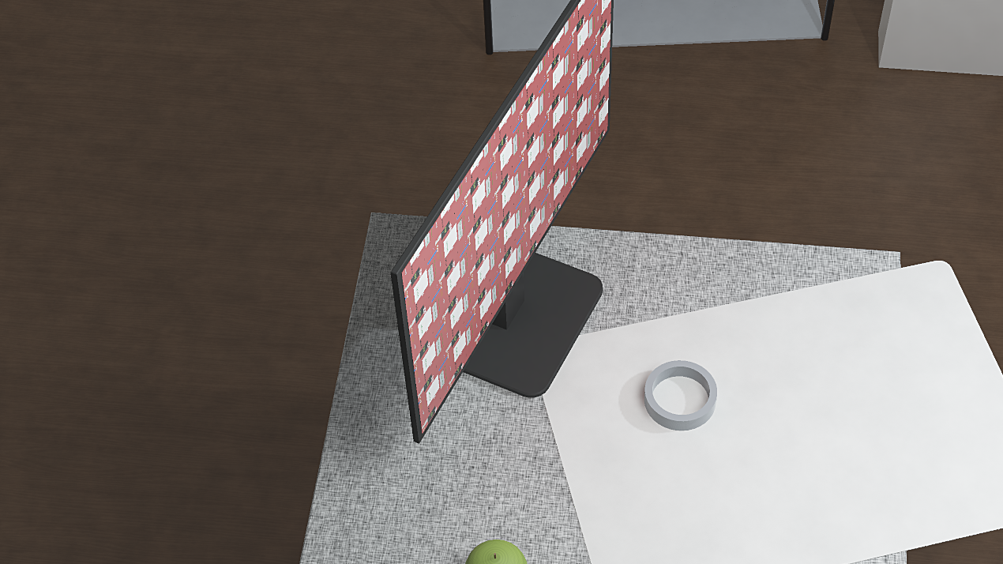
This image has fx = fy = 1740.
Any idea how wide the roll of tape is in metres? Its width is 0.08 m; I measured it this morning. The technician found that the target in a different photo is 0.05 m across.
0.08 m.
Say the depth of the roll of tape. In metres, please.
About 1.96 m.
